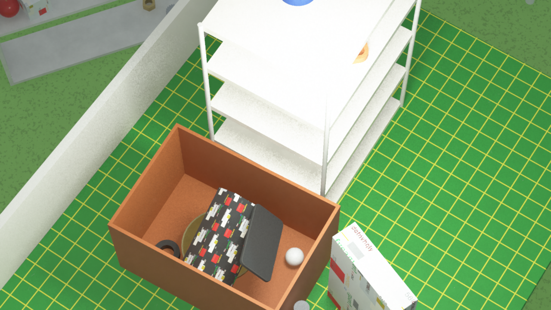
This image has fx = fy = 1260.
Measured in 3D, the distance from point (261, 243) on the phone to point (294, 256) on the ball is 0.16 m.
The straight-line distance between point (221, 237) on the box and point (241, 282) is 0.18 m.
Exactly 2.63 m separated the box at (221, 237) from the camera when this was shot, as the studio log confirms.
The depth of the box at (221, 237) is 2.63 m.
